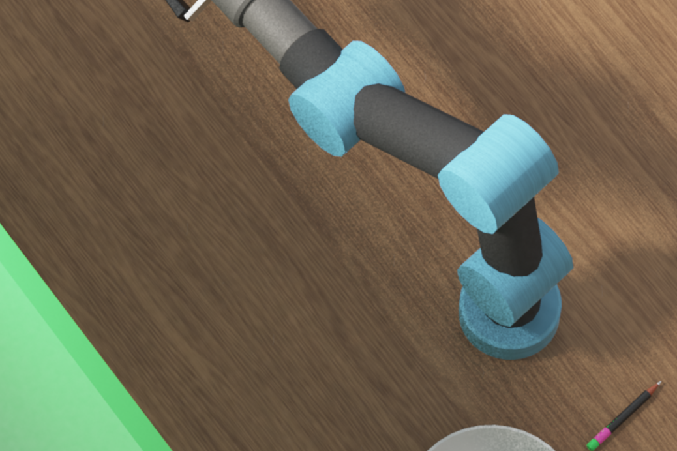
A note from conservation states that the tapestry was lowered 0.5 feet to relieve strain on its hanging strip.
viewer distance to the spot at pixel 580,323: 12.9 feet
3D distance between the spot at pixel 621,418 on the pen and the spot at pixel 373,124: 1.3 feet
